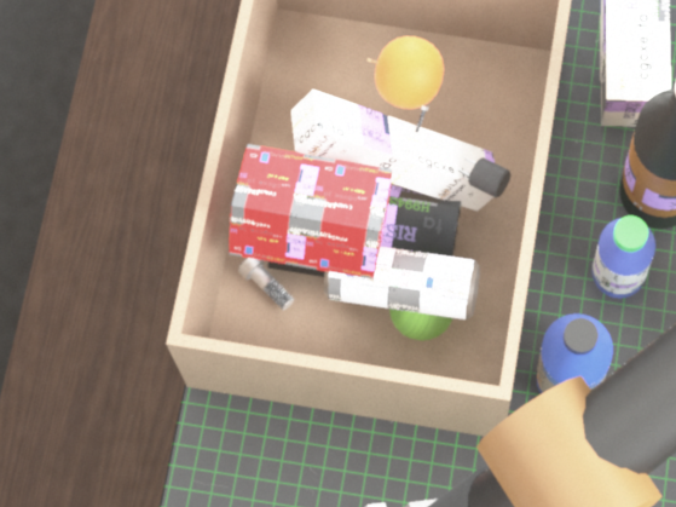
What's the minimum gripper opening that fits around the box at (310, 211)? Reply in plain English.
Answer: I'd say 0.13m.
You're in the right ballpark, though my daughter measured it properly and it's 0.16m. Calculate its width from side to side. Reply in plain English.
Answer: That's given as 0.16m.
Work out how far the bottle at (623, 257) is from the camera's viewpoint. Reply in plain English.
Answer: It's 2.29m away.
